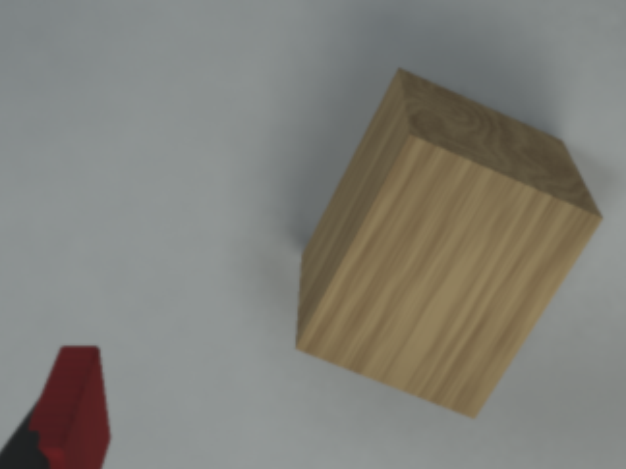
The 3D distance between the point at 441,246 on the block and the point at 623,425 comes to 9.7 centimeters.
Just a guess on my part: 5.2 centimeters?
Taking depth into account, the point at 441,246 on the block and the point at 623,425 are 9.7 centimeters apart.
